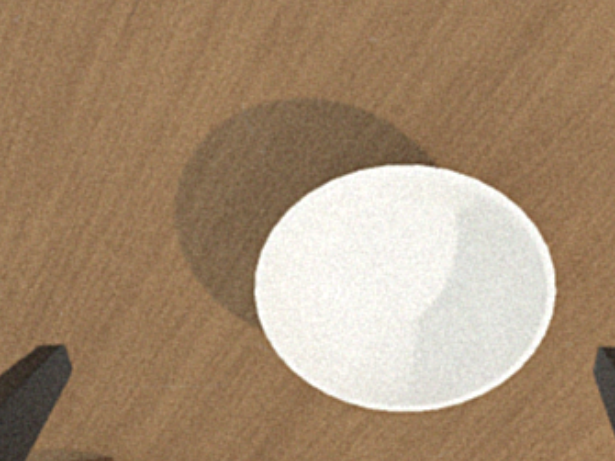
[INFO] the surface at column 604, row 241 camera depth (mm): 261
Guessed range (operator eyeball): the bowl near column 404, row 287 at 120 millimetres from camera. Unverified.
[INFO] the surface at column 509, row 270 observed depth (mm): 257
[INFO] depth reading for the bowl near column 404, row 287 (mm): 283
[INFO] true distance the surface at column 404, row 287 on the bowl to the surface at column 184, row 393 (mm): 144
